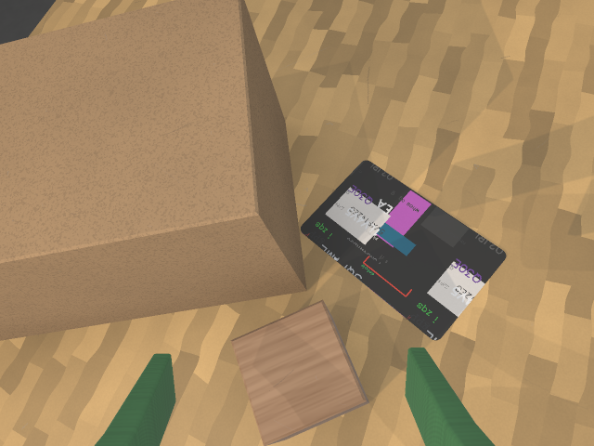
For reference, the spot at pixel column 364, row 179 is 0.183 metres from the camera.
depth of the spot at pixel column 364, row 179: 0.183 metres.
